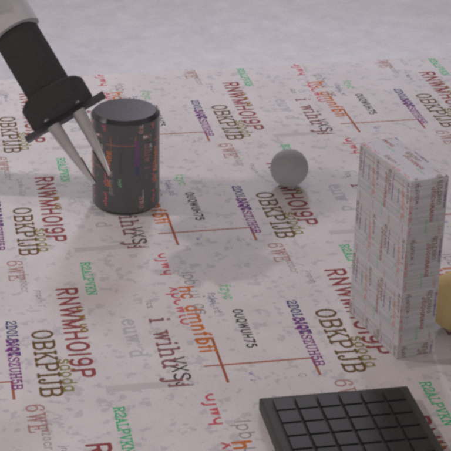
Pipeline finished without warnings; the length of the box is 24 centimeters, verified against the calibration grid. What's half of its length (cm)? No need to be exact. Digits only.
12
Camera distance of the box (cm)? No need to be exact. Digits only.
163
